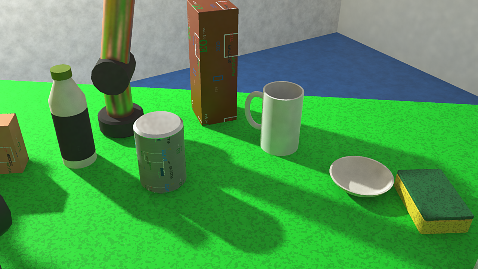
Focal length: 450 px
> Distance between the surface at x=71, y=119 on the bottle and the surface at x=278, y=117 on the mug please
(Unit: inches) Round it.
Looks like 13 inches.
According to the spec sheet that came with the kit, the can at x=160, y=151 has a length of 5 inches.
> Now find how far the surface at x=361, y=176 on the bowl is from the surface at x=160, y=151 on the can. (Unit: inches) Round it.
It comes to 13 inches.
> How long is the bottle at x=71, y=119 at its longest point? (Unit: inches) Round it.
7 inches end to end.
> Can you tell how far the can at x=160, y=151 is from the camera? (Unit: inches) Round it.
That's 26 inches.
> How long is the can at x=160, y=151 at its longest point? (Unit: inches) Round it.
It's 5 inches.
